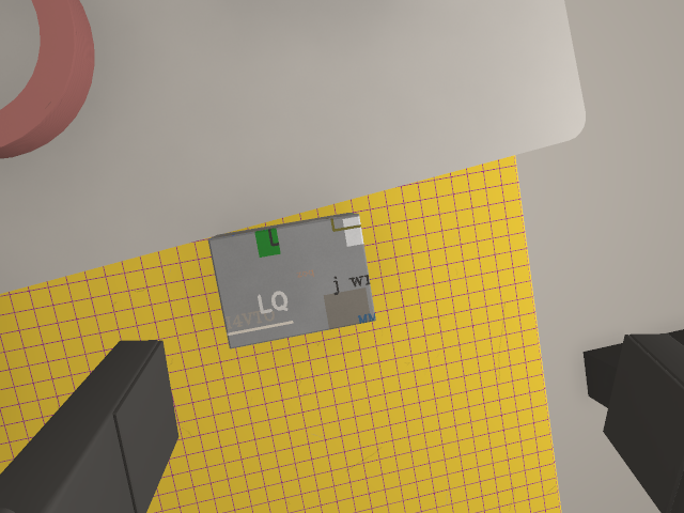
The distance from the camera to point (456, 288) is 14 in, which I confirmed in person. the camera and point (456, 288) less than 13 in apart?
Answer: No.
